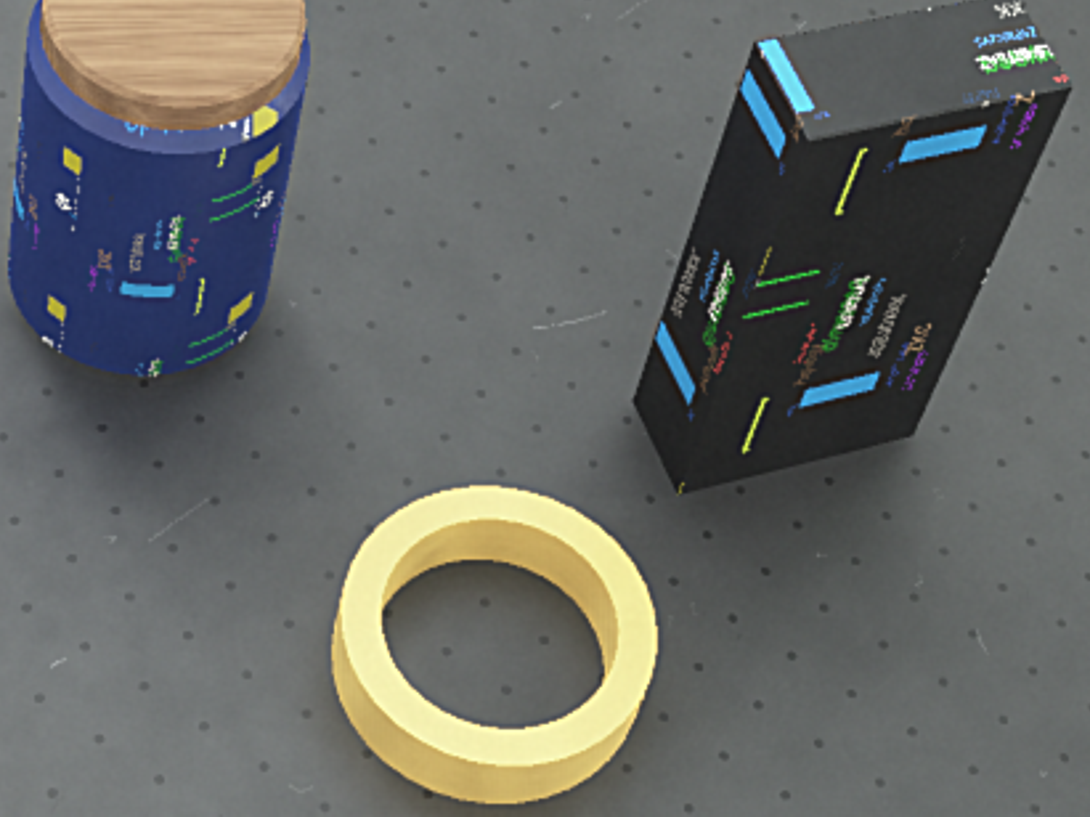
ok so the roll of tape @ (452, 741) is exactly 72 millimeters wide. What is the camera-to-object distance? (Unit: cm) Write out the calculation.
Physical size = 7.2 cm (as stated)
Edges: (344, 596), (643, 696)
Size in the image = √((643 − 344)² + (696 − 596)²) = 315 px
Focal length ≈ 3160 px
Distance = focal length × physical size / size in the image = 3160 × 7.2 / 315 = 72.2 cm
